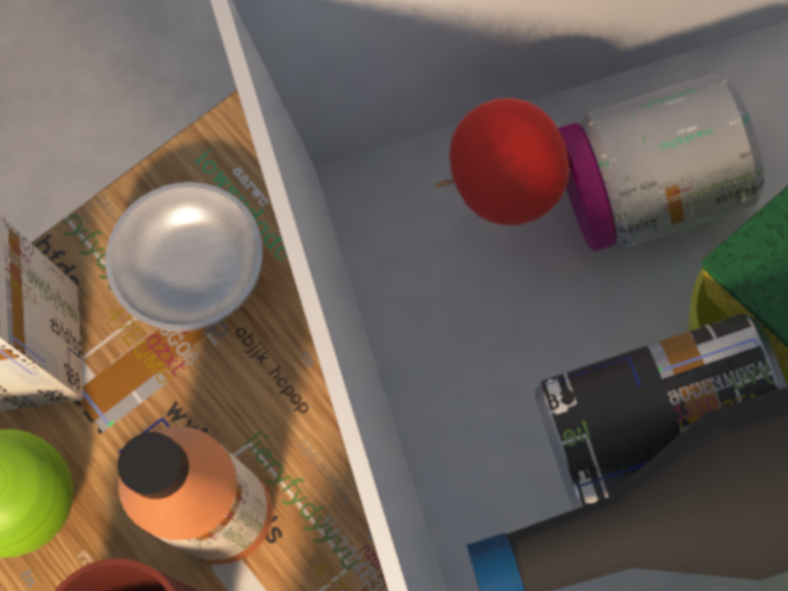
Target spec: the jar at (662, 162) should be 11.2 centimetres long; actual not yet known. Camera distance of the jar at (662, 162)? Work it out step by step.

Real size ≈ 10.4 cm
Endpoints: (567, 192), (753, 133)
Size in the image = √((753 - 567)² + (192 - 133)²) = 195 px
Focal length ≈ 1550 px
Depth = focal length × real size / size in the image = 1550 × 10.4 / 195 = 82.7 cm
